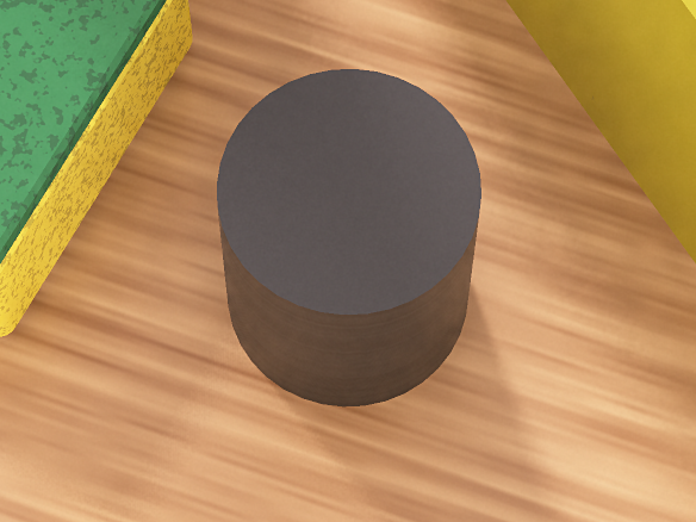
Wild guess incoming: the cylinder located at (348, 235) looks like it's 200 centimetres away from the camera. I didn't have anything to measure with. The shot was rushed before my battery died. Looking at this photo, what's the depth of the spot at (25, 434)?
Approx. 49.4 centimetres
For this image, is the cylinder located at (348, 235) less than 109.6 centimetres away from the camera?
Yep
